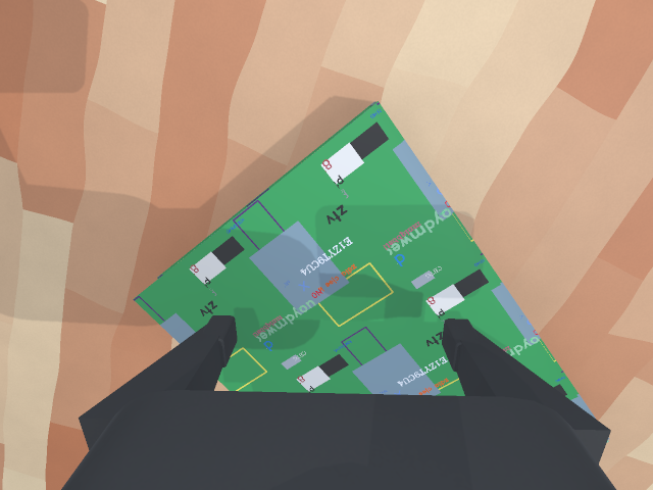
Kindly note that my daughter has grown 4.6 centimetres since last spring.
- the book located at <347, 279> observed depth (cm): 14.1
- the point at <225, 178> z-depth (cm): 15.1
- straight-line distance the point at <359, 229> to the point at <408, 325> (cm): 4.5
